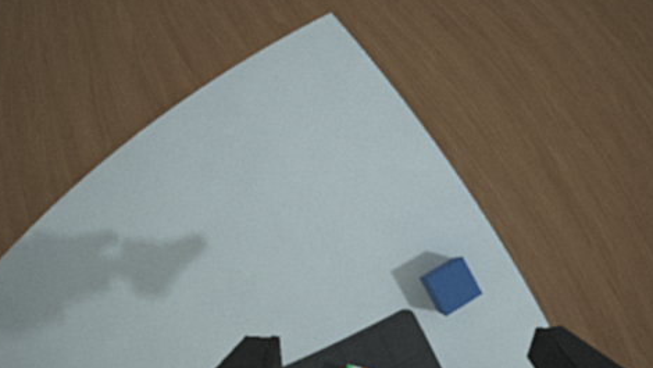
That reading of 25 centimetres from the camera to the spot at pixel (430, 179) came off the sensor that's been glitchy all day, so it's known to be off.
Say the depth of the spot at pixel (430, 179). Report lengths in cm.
Around 30.1 centimetres
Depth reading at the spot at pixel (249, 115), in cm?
Around 33.1 centimetres
